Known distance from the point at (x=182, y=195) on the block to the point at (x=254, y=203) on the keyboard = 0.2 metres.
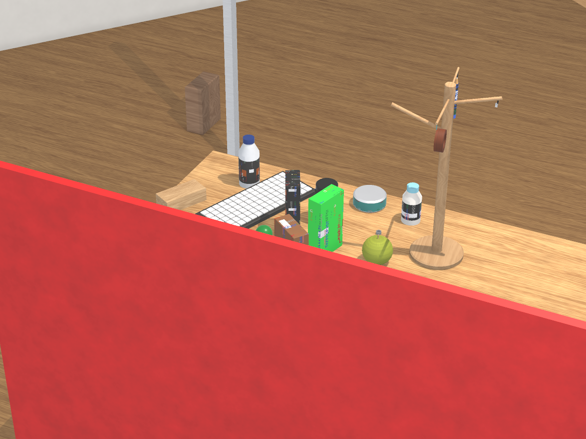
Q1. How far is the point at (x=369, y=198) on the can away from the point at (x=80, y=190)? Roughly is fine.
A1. approximately 1.1 metres

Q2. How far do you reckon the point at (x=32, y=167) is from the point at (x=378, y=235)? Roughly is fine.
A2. approximately 2.5 metres

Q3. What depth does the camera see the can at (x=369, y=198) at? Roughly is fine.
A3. approximately 3.4 metres

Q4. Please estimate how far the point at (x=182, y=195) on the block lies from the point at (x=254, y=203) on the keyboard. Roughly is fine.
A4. 0.2 metres

